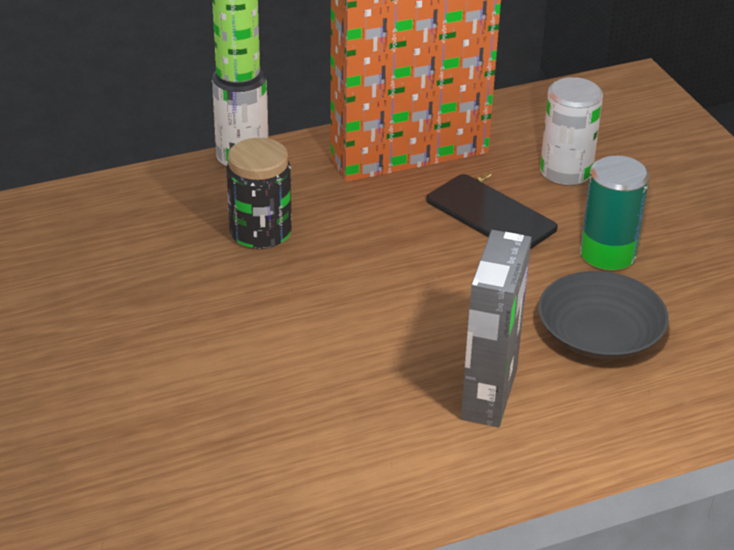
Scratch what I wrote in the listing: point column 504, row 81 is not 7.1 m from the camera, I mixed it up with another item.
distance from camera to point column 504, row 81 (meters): 3.62
